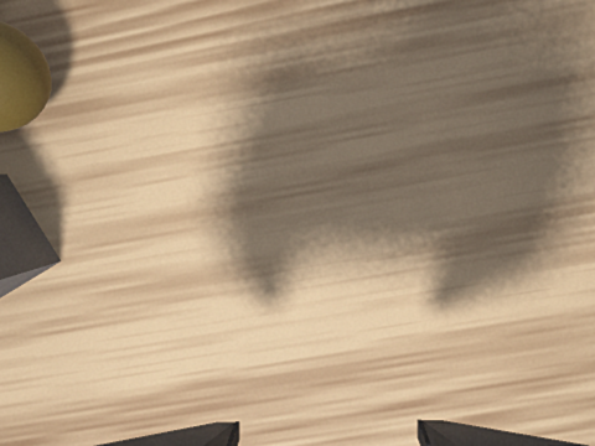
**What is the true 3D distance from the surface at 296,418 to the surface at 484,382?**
7.8 centimeters

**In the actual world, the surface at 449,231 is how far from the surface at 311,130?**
6.7 centimeters

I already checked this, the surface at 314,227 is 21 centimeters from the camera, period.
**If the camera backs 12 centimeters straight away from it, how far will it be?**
33 centimeters

